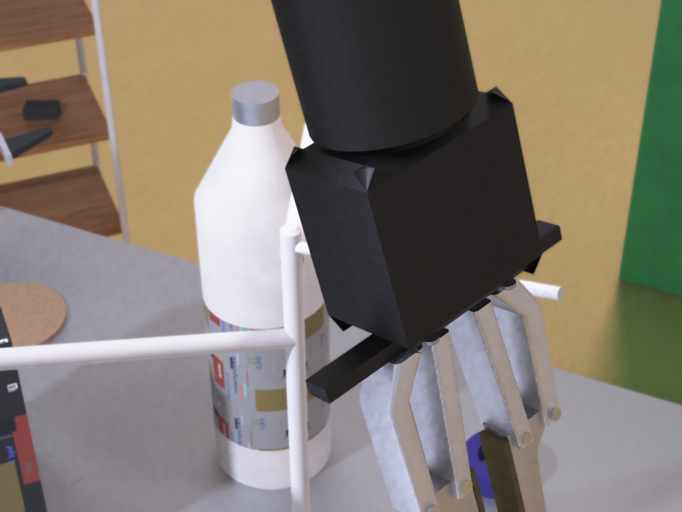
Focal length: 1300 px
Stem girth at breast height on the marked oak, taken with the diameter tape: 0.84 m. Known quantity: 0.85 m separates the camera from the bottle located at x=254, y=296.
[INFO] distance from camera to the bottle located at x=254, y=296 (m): 0.85
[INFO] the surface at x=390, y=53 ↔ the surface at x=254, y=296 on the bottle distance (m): 0.52
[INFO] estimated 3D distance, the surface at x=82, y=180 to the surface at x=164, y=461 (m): 1.39
